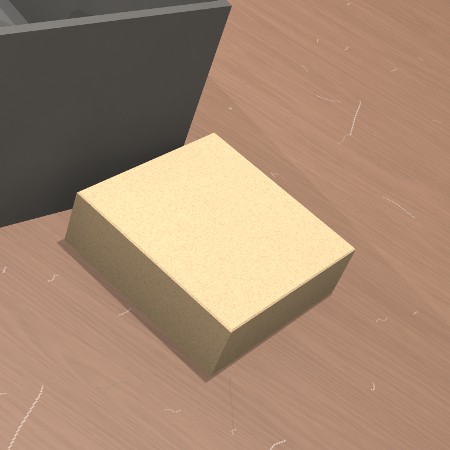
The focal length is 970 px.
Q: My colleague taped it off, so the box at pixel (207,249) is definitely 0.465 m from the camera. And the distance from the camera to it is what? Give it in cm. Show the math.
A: Depth = 46.5 cm, as given
There's nothing to calculate: the depth is 46.5 cm.
